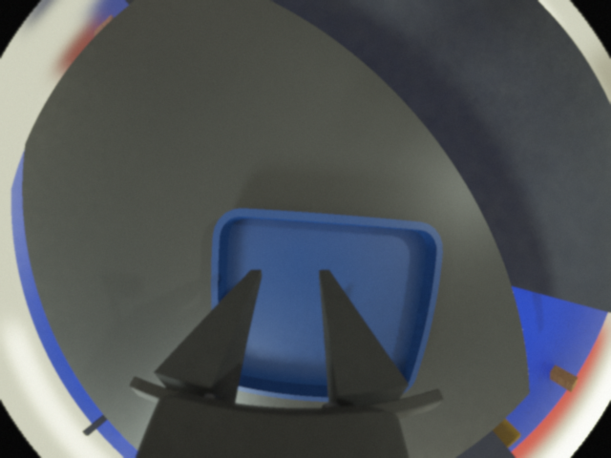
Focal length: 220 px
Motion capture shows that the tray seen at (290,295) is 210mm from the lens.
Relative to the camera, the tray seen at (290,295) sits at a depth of 210mm.
